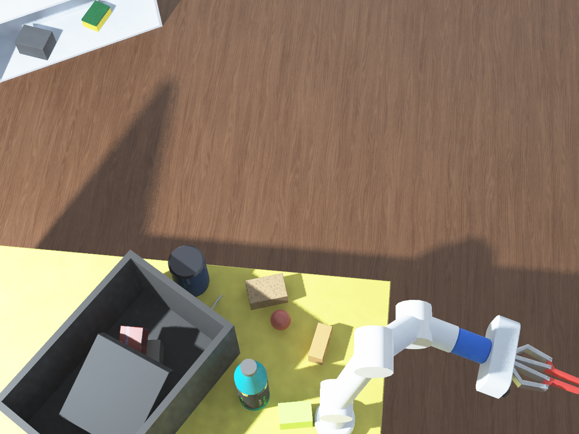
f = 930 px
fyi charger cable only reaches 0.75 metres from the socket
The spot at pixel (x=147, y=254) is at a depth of 2.74 metres.
